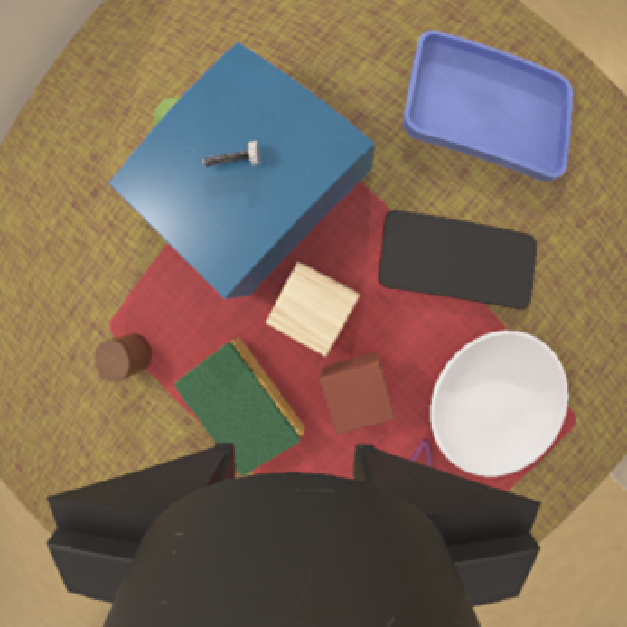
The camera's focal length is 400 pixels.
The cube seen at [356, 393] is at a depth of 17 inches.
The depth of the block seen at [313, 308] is 16.7 inches.
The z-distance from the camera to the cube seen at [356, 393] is 17 inches.
